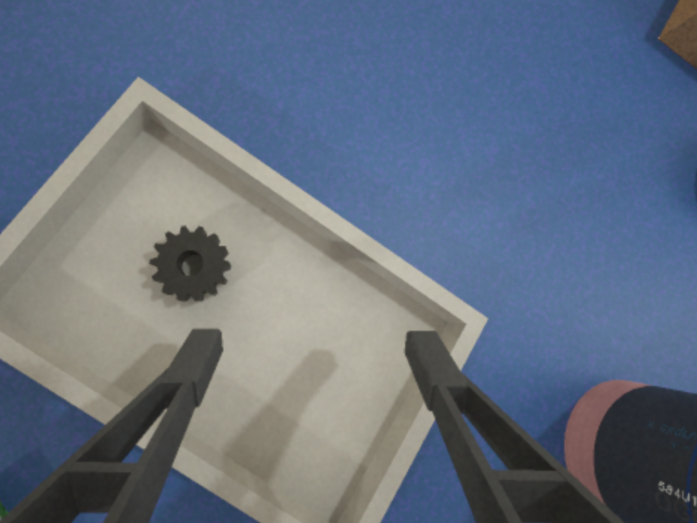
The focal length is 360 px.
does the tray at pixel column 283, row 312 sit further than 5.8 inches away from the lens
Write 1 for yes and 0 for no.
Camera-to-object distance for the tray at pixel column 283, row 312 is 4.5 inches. 0
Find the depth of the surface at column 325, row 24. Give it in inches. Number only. 5.3
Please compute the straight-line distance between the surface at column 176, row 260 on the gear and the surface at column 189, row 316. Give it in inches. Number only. 0.8
